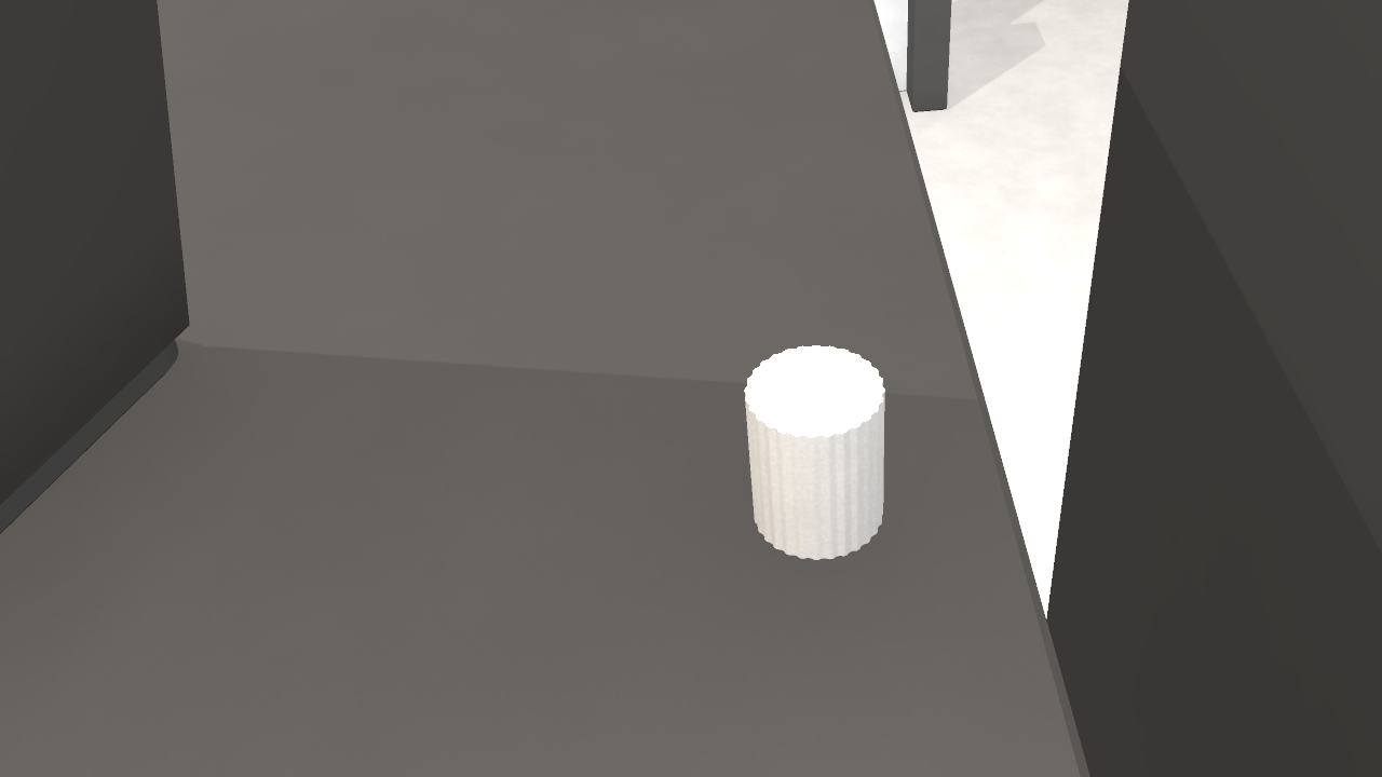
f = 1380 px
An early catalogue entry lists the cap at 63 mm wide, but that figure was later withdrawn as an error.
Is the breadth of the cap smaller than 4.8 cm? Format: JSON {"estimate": true}
